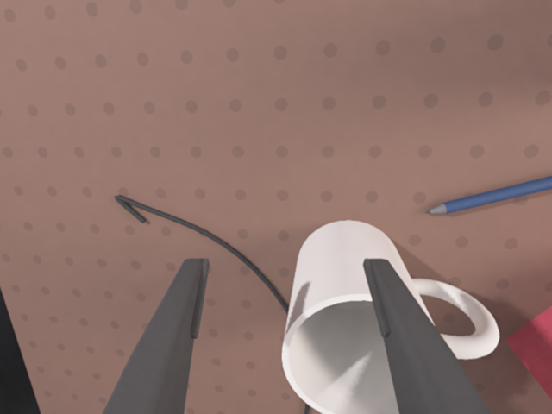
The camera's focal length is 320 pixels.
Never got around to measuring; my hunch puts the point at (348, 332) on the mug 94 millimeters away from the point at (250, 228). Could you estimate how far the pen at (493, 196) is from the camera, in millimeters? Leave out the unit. 194
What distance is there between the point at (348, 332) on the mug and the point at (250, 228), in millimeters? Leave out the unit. 99
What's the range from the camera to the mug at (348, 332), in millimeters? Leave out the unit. 213
